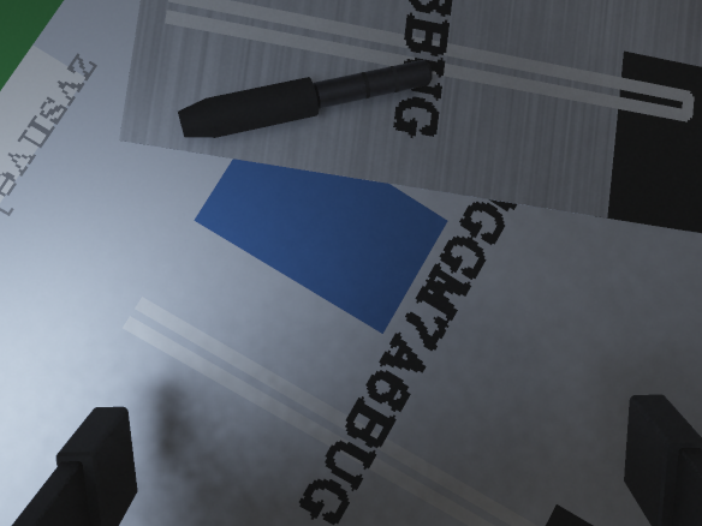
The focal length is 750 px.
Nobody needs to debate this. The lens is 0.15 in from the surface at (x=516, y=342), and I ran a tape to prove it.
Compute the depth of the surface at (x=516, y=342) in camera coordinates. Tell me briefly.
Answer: 0.15 in can't be right. It looks like about 7.5 in.
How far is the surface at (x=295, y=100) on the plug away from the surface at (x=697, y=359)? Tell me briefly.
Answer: My estimate is 5 in.
